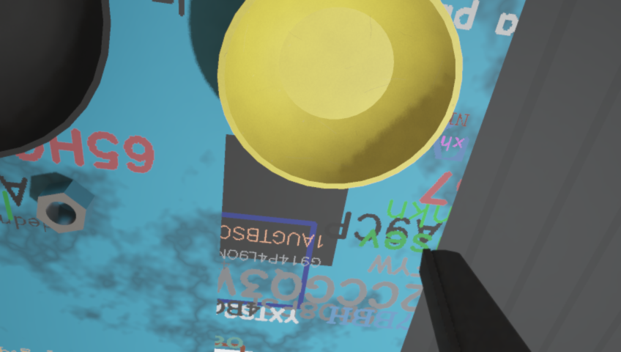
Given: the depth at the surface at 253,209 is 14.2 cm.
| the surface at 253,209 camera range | 14.2 cm |
